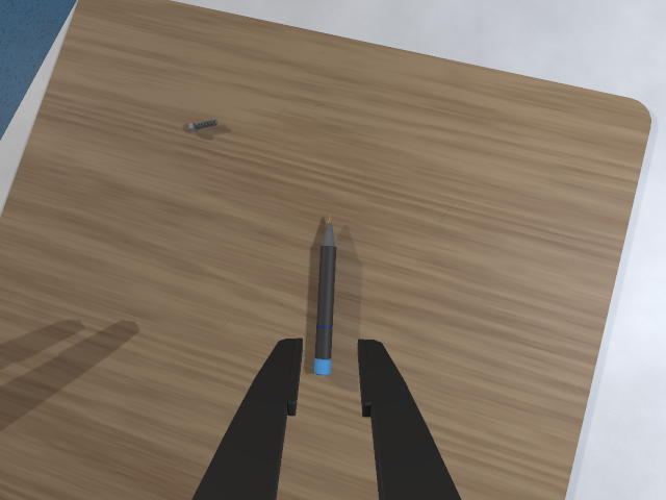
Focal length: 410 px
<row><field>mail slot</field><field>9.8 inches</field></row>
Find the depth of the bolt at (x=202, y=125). 11.1 inches
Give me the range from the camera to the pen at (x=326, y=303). 10 inches
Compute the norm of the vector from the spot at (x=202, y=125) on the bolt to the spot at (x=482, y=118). 7.3 inches
